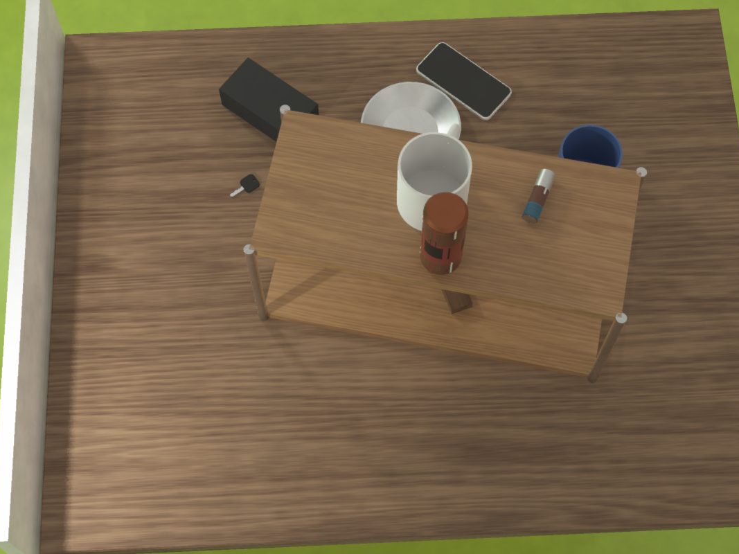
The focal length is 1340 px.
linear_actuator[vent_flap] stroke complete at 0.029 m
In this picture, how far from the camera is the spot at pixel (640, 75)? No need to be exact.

Approx. 2.1 m.

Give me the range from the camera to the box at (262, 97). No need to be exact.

Approx. 2 m.

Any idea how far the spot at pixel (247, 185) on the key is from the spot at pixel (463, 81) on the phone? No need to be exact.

Approx. 0.4 m.

